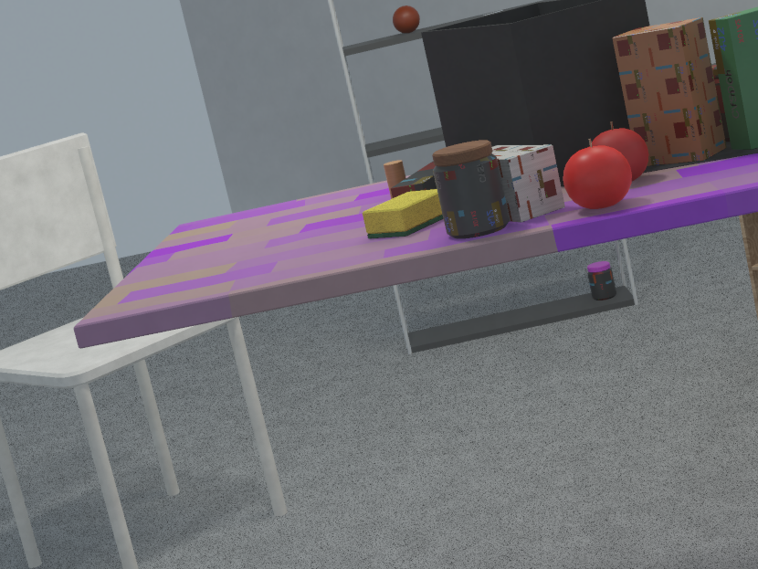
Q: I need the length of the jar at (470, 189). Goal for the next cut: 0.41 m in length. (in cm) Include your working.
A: Distance ≈ 167.4 cm
Edges: (460, 143), (480, 236)
Size in the image = √((480 − 460)² + (236 − 143)²) = 95 px
Focal length ≈ 1430 px
Physical size = distance × size in the image / focal length = 167.4 × 95 / 1430 = 11.1 cm
